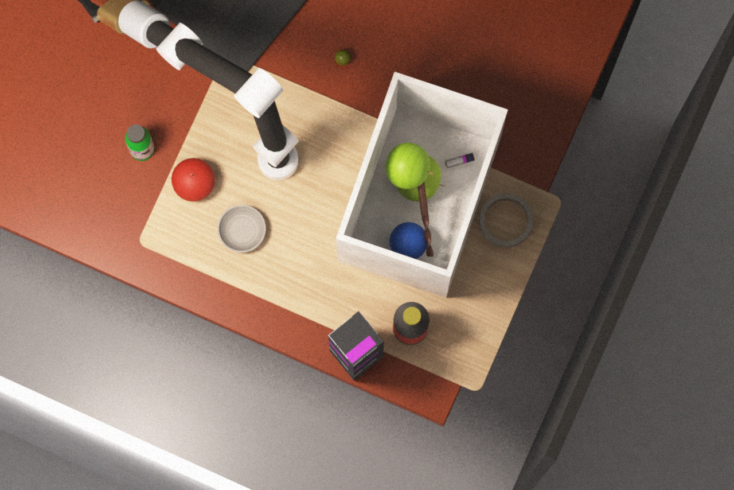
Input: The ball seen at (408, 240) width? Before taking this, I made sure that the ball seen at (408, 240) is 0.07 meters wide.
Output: 0.07 meters.
